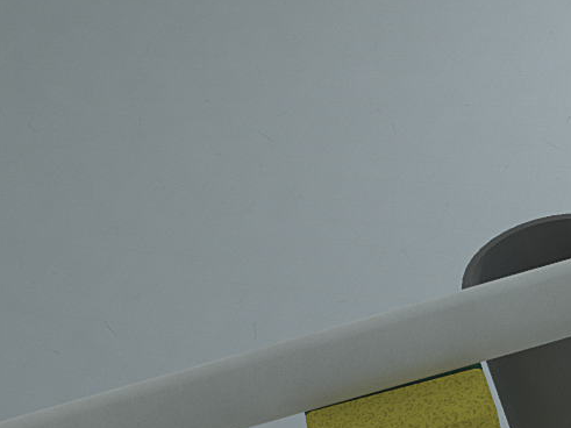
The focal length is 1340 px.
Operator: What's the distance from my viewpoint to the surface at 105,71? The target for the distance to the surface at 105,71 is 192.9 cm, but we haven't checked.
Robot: 159.6 cm
